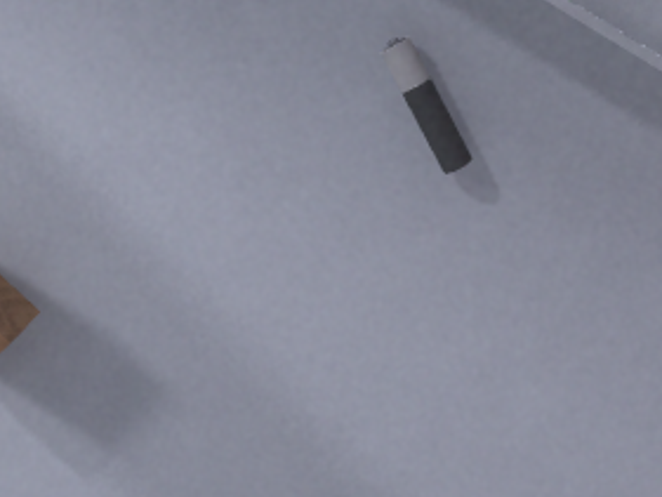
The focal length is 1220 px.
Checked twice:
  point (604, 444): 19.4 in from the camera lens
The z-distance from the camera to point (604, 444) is 19.4 in.
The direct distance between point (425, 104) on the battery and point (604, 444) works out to 6.3 in.
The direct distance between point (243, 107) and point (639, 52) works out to 5.9 in.
